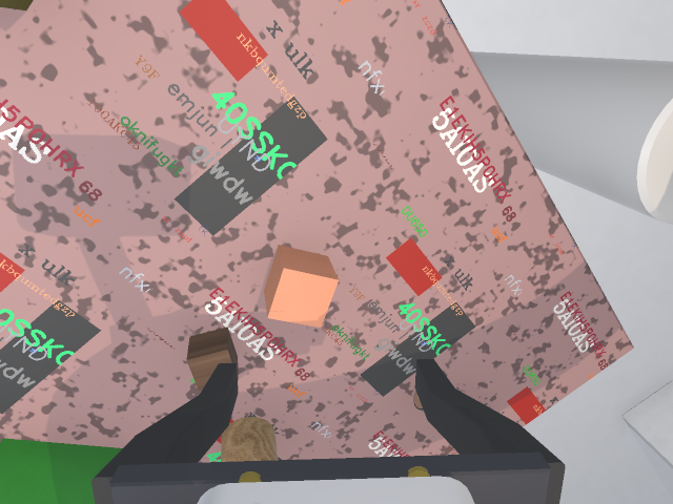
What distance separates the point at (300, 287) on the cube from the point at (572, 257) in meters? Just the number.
0.181
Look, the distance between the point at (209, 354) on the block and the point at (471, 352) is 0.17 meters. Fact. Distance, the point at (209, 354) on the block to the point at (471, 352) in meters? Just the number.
0.17
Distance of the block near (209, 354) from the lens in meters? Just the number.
0.243
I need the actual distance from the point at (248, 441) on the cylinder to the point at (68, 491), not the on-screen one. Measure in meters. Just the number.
0.096
